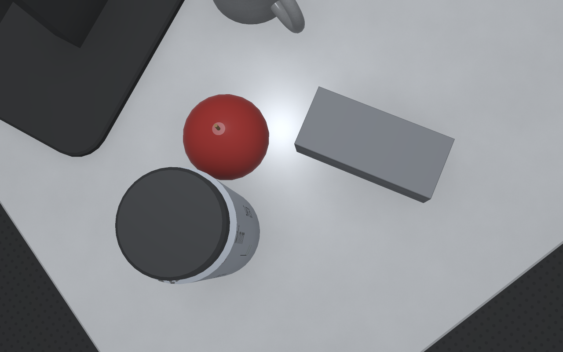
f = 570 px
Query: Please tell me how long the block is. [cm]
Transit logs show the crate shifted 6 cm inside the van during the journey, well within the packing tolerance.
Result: 11 cm
